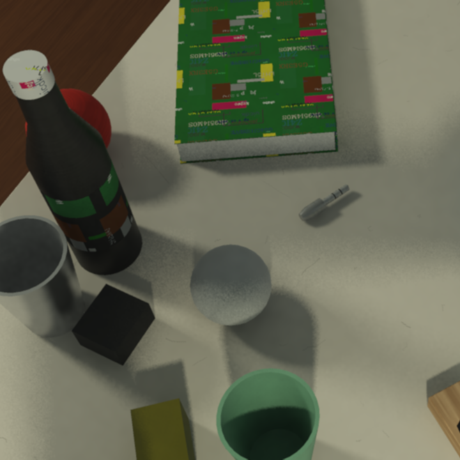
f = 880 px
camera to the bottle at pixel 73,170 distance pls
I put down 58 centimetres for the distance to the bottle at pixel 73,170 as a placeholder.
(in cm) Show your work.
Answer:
Real span ≈ 5.9 cm
Edges: (33, 179), (104, 144)
Apparent span = √((104 - 33)² + (179 - 144)²) = 79 px
Depth = focal length × real span / apparent span = 880 × 5.9 / 79 = 65.7 cm
